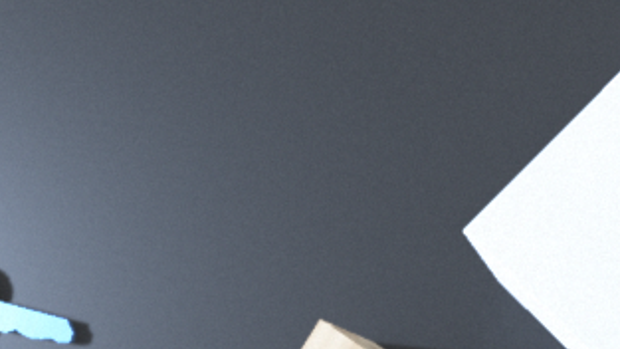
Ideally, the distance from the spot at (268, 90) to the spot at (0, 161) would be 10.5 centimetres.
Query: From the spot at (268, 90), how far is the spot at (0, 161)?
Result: ~8.7 centimetres
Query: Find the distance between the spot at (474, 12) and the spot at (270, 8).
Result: ~6 centimetres
